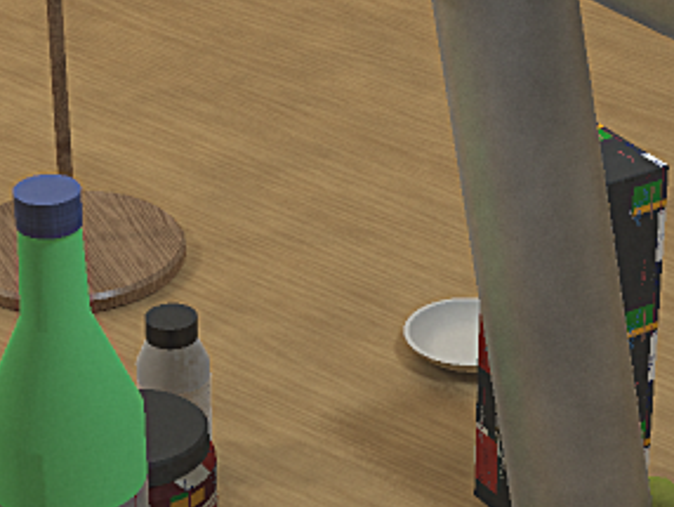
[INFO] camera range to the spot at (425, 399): 59.9in
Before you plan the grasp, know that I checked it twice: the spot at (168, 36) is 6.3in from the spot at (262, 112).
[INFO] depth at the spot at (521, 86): 42.9in
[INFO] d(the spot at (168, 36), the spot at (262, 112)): 6.3in
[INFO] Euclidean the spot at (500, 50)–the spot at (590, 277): 4.4in
